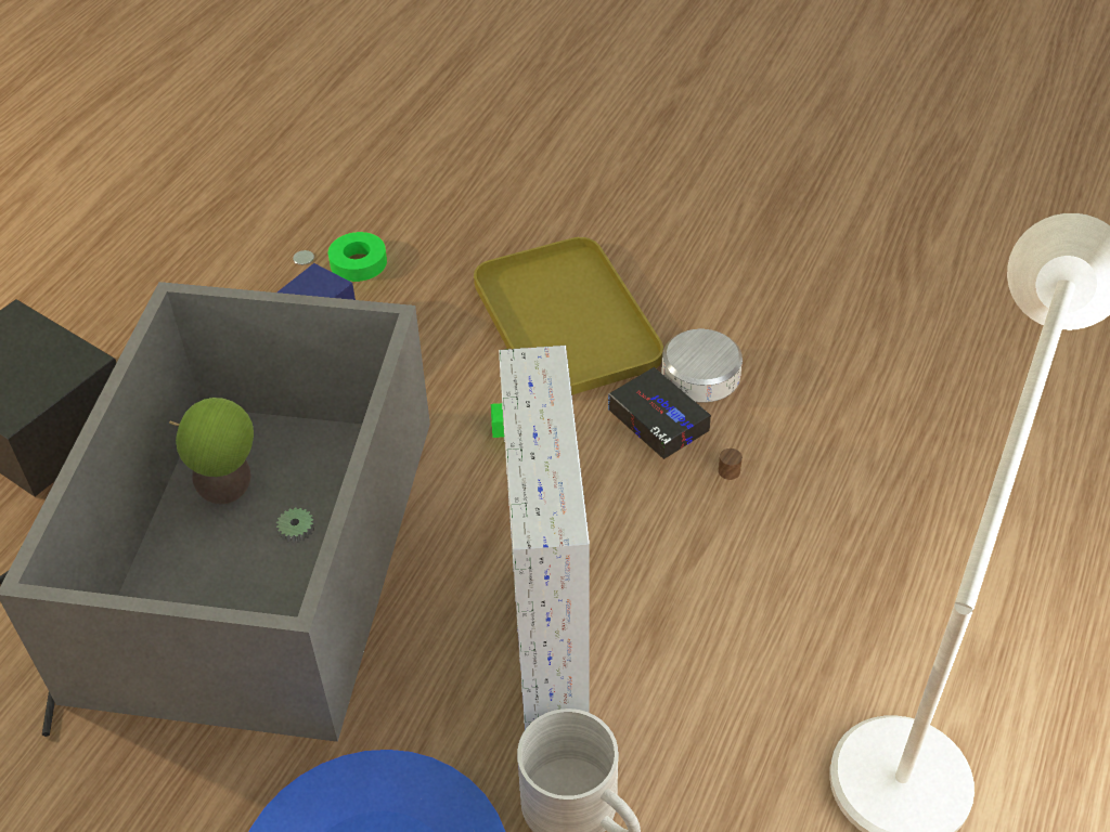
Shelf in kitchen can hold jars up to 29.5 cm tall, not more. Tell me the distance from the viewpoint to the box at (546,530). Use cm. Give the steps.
Real size ≈ 5.4 cm
Edge pixels: (512, 539), (588, 534)
Apparent size = √((588 - 512)² + (539 - 534)²) = 76 px
Focal length ≈ 1370 px
Depth = focal length × real size / apparent size = 1370 × 5.4 / 76 = 97.3 cm
